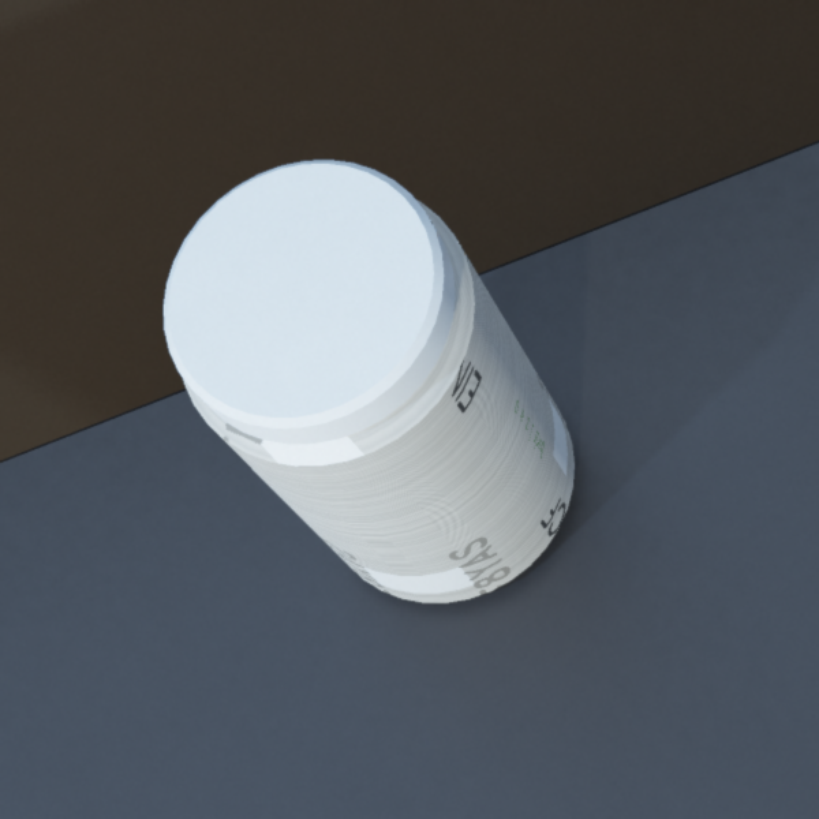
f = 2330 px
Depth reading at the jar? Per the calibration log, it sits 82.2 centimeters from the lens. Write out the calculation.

Distance ≈ 82.2 cm (your figure)
No estimate is needed, so the answer is 82.2 cm.
